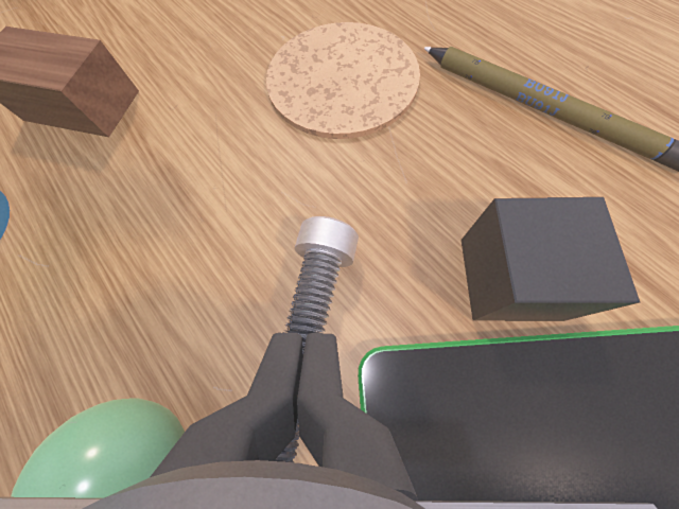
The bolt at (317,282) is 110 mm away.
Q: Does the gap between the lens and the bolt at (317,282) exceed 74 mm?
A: Yes.
